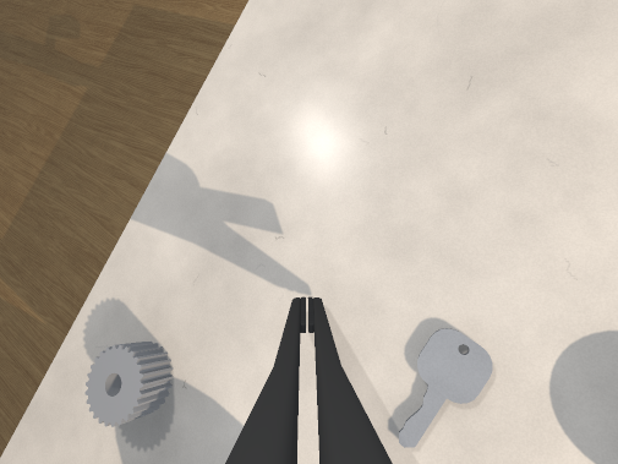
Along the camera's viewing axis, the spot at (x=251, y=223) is 17.7 centimeters out.
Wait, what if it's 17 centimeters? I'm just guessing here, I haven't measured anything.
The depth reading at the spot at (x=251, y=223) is 17.7 centimeters.
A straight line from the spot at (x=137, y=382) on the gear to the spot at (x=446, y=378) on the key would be 14 centimeters long.
